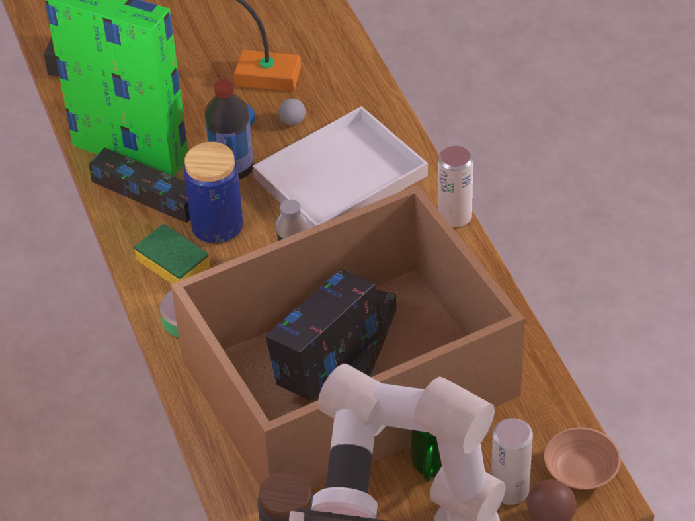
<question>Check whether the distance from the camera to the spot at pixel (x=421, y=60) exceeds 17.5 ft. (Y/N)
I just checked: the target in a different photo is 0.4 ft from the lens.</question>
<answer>N</answer>
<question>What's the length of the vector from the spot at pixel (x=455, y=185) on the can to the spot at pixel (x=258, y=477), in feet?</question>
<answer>1.9 ft</answer>
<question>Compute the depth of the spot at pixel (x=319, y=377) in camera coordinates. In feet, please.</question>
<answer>8.8 ft</answer>
